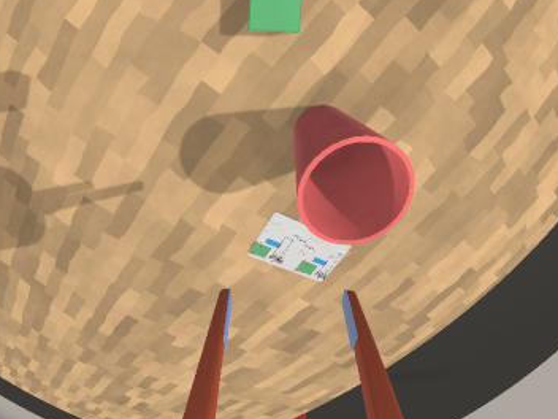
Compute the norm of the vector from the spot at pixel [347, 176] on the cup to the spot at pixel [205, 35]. 14.3 cm
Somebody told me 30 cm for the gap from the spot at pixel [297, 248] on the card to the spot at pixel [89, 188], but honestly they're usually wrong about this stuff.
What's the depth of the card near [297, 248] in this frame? 30.9 cm
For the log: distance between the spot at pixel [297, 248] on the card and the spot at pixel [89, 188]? 19.9 cm
